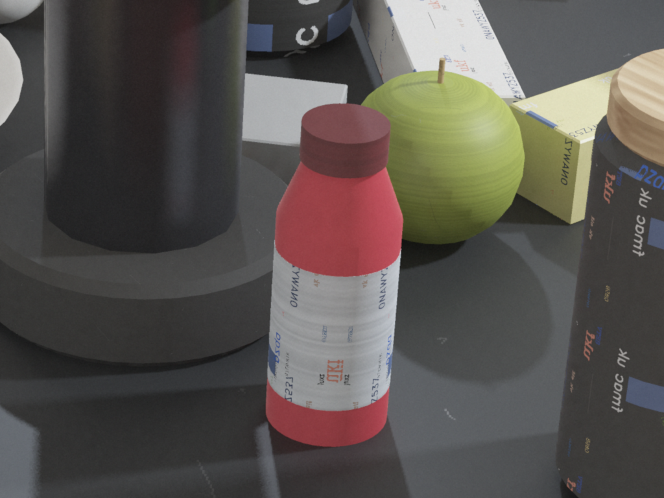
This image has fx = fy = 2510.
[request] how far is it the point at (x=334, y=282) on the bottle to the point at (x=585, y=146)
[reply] 203 mm
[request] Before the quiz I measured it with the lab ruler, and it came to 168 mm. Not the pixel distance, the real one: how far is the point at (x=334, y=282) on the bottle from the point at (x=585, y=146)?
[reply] 168 mm
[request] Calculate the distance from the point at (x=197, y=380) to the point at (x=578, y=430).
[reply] 123 mm
